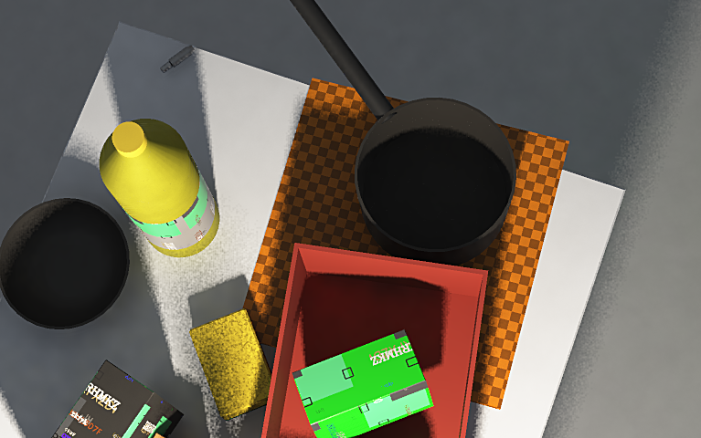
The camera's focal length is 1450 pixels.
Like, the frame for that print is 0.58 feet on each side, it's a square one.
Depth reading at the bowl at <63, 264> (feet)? 5.3 feet.
